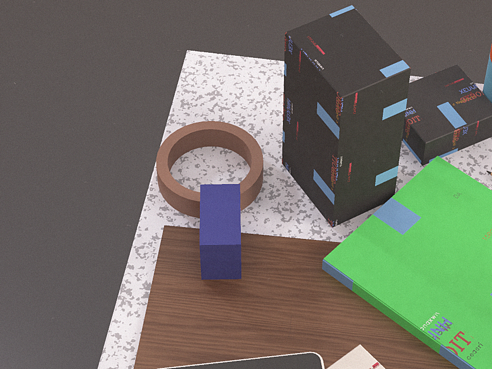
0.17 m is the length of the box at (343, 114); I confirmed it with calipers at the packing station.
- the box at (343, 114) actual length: 0.17 m.
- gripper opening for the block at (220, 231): 0.03 m.
